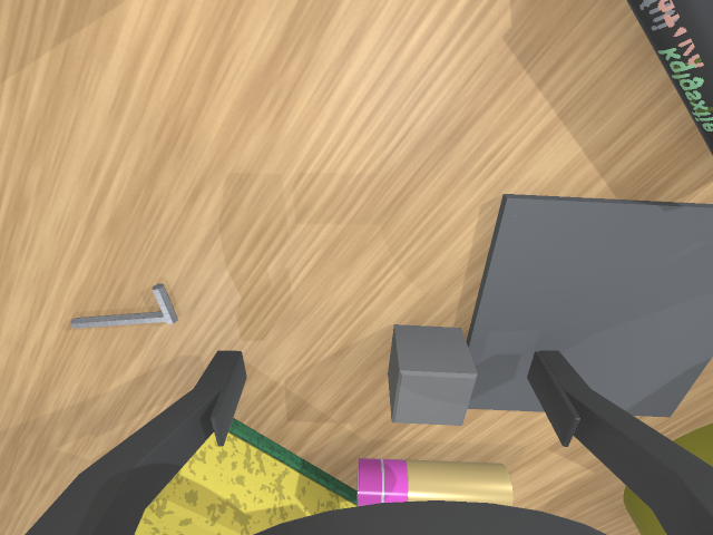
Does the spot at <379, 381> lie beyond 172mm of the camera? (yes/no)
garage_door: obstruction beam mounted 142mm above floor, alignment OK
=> no
